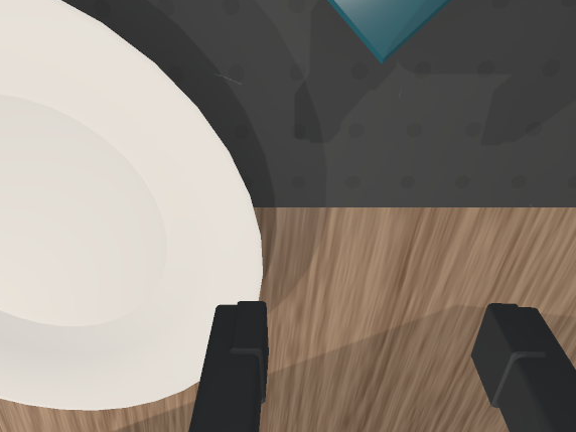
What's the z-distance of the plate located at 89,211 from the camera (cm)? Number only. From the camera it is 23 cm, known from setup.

23

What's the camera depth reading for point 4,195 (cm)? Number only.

22.7

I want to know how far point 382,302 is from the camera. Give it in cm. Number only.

26.2

